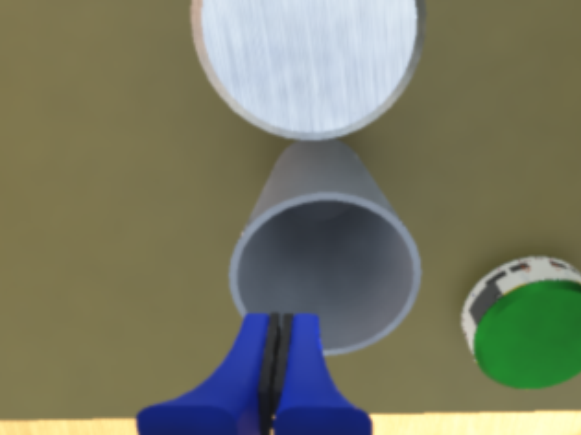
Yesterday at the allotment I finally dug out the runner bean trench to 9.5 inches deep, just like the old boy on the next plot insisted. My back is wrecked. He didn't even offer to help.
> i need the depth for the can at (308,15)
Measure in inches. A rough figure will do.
6 inches from the camera.
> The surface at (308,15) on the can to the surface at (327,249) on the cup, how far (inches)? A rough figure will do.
Somewhere around 6 inches.
